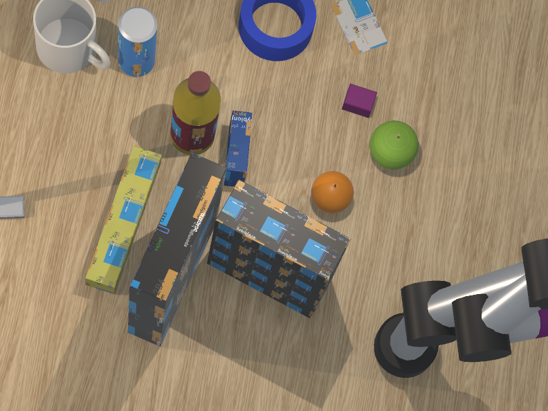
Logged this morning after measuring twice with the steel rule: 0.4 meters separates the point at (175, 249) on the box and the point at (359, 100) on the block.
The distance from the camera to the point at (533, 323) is 1.8 meters.
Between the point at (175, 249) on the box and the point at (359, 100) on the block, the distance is 0.4 meters.
